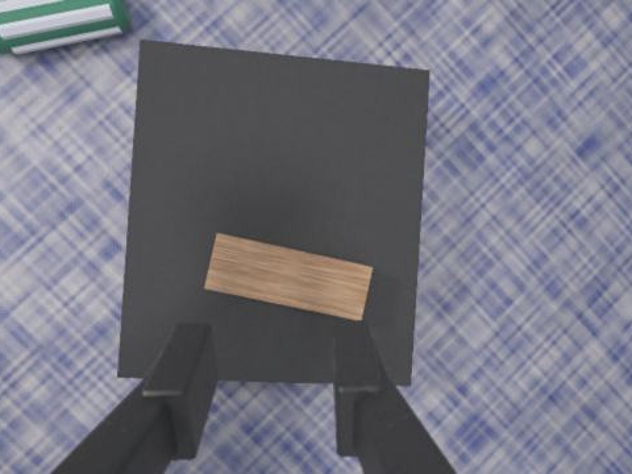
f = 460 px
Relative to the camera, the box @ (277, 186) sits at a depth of 21.3 centimeters.
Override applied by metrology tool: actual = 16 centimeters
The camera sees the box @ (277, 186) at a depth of 16 centimeters.
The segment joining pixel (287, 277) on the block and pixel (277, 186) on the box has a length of 3.4 centimeters.
